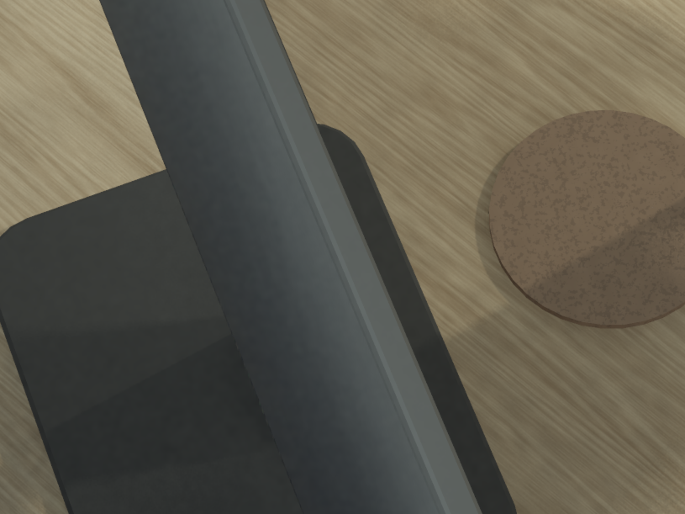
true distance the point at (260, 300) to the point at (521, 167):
311 mm
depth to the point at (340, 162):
1179 mm
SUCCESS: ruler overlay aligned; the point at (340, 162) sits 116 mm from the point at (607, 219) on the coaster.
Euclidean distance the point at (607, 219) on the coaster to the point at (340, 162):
116 mm
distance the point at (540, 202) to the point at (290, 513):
176 mm
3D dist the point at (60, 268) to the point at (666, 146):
264 mm
